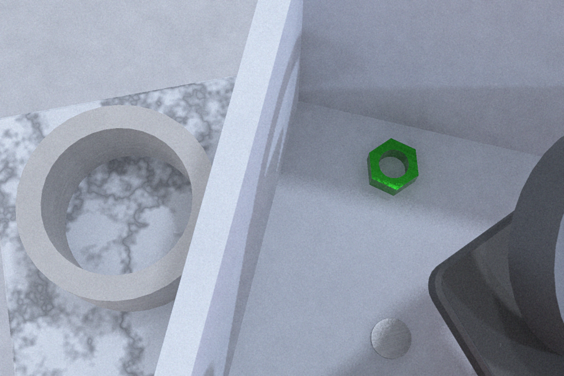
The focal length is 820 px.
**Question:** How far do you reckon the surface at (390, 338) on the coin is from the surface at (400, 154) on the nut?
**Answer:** 10 centimeters.

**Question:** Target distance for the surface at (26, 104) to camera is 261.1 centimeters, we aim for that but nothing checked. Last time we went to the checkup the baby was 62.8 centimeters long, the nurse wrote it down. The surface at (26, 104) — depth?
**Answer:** 134.2 centimeters.

